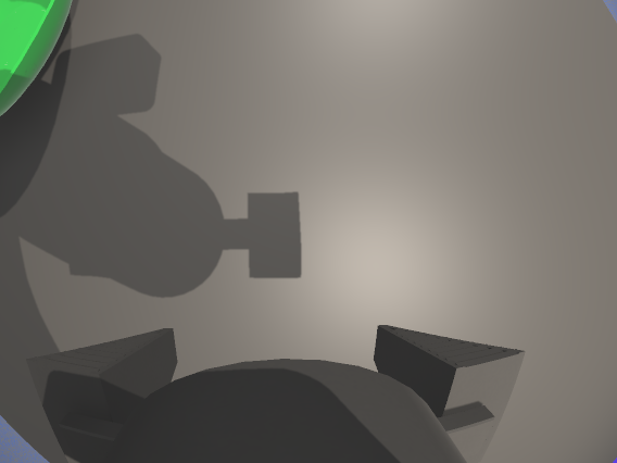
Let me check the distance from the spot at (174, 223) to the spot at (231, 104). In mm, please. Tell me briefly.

roughly 73 mm

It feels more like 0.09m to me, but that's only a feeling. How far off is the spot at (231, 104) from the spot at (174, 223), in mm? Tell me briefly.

Roughly 73 mm in a straight line.

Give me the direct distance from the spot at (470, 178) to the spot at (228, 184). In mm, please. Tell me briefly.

roughly 148 mm

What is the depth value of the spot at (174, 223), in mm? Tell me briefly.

It's roughly 157 mm from the lens.

